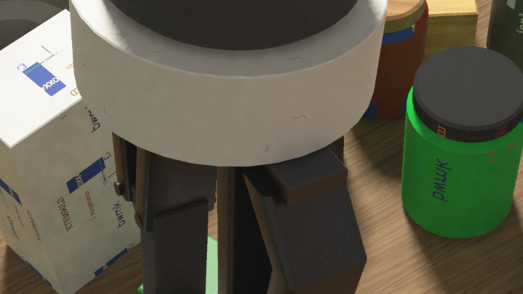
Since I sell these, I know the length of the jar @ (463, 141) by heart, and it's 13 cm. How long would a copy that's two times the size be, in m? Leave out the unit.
0.26
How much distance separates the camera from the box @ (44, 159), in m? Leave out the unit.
0.655
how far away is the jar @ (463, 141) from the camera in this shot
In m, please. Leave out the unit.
0.695
